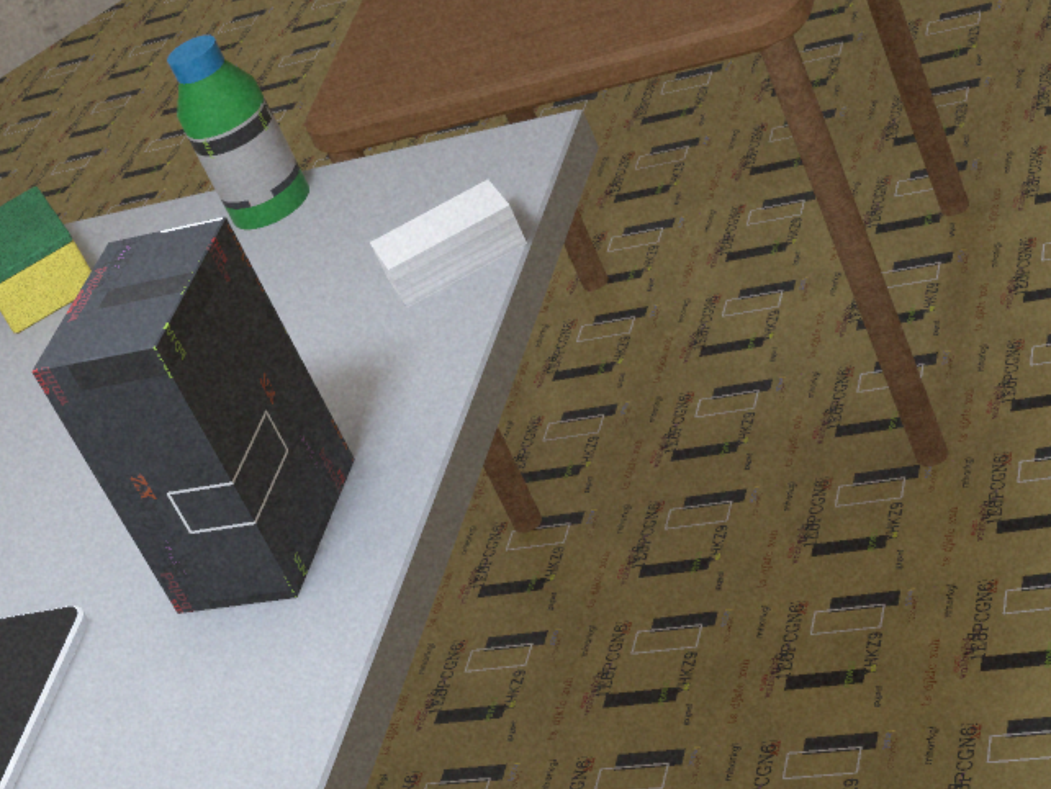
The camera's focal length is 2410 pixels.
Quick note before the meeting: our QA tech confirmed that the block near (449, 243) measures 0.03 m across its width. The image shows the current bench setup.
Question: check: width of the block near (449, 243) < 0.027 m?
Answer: No

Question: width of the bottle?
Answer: 0.035 m

